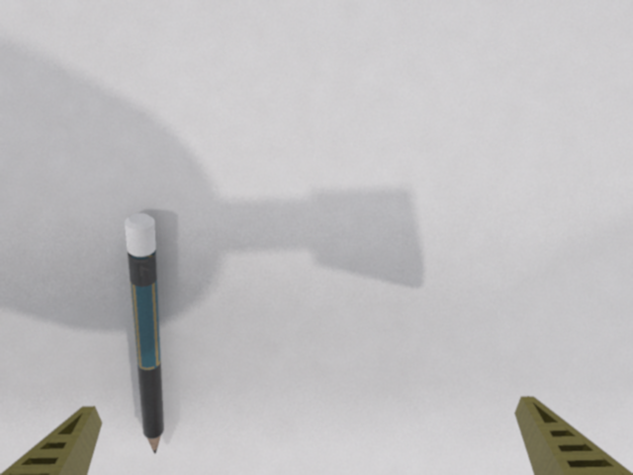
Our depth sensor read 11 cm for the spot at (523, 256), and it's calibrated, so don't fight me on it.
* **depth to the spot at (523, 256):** 11 cm
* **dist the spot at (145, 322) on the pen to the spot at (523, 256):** 8.7 cm
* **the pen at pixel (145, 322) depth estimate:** 10.9 cm
